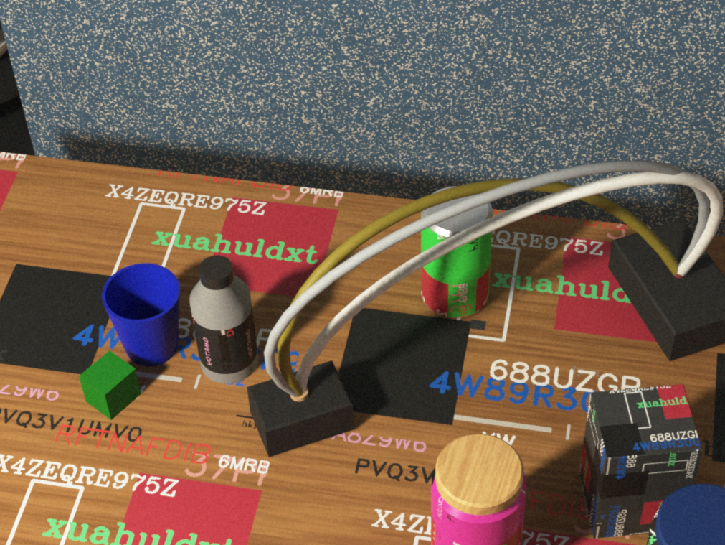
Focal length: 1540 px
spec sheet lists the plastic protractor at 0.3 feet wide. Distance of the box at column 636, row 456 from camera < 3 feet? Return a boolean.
false

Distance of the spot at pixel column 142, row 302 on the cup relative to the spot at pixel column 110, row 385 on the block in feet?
0.3 feet

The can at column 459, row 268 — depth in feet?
4.7 feet

